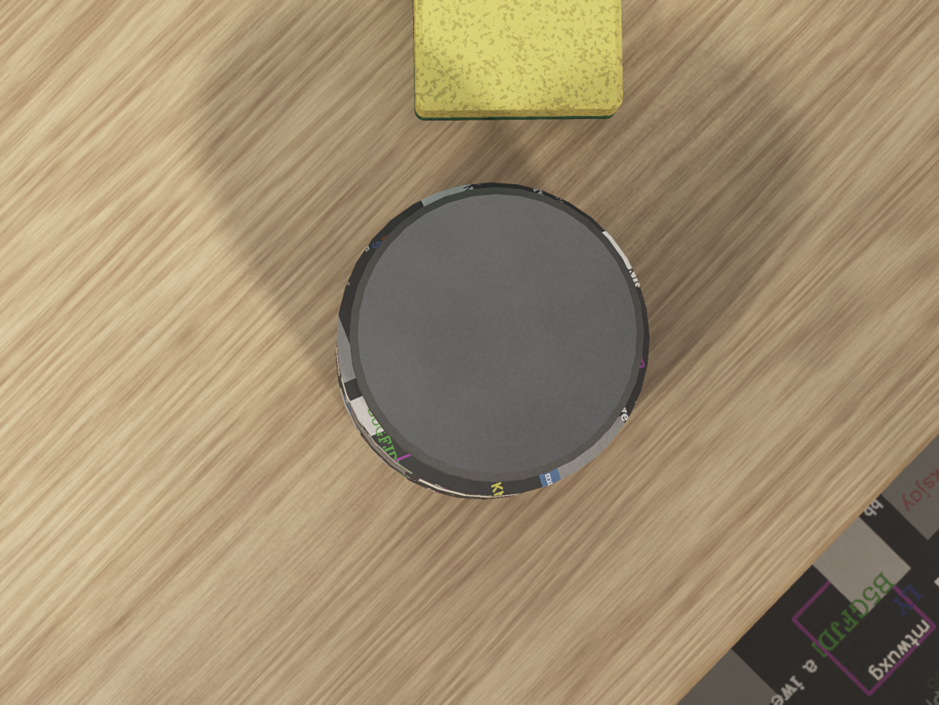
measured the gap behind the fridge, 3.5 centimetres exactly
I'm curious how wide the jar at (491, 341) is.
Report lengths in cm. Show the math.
Depth ≈ 84.3 cm
Opposite edges: (337, 330), (648, 352)
Apparent size = √((648 − 337)² + (352 − 330)²) = 312 px
Focal length ≈ 3330 px
Actual size = depth × apparent size ÷ focal length = 84.3 × 312 ÷ 3330 = 7.9 cm
